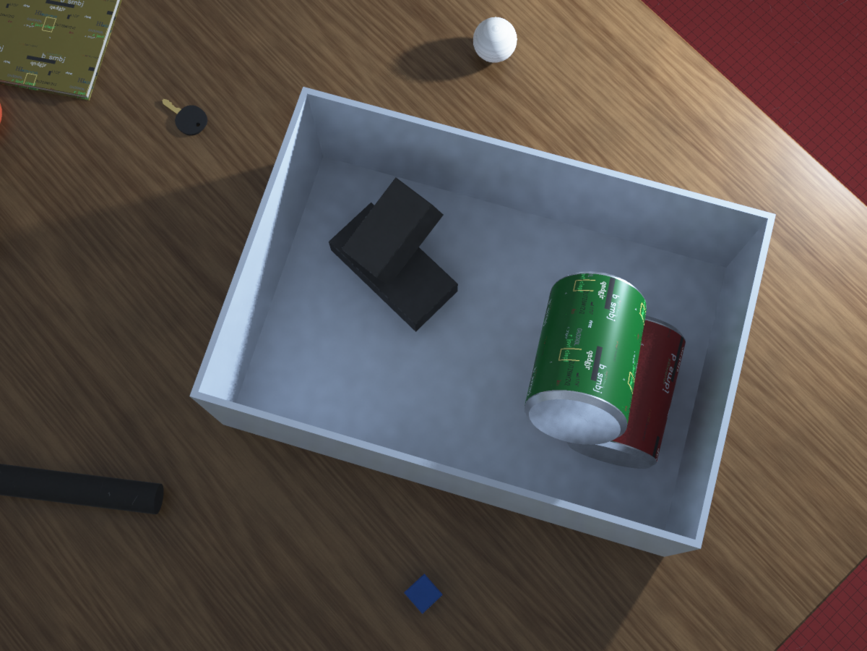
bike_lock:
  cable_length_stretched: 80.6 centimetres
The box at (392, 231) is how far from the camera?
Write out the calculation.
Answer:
Actual span ~ 7.4 cm
Endpoints: (364, 267), (420, 195)
Span in the image = sqrt((420 - 364)**2 + (267 - 195)**2) = 91 px
Focal length ~ 1020 px
Distance from the camera = focal length * actual span / span in the image = 1020 * 7.4 / 91 = 82.9 cm
